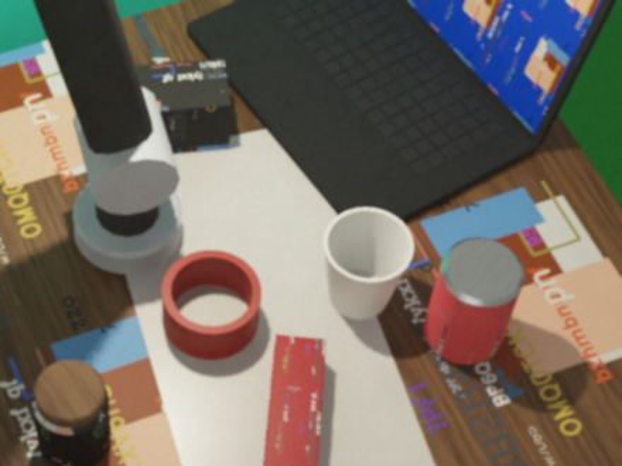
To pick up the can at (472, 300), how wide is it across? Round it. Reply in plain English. My estimate is 7 cm.
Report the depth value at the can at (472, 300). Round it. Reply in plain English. Somewhere near 135 cm.
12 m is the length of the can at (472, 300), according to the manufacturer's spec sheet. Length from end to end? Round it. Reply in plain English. It looks closer to 12 cm, so I'd double-check that 12 m.
